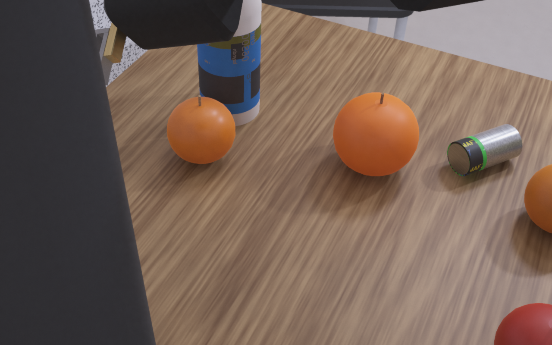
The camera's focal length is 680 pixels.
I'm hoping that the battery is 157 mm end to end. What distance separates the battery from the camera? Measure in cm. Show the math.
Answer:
Physical size: about 6.9 cm
Opposite edges: (449, 162), (520, 137)
Size in pixels = sqrt((520 - 449)^2 + (162 - 137)^2) = 75 px
Distance = focal length * physical size / size in pixels = 680 * 6.9 / 75 = 62.6 cm
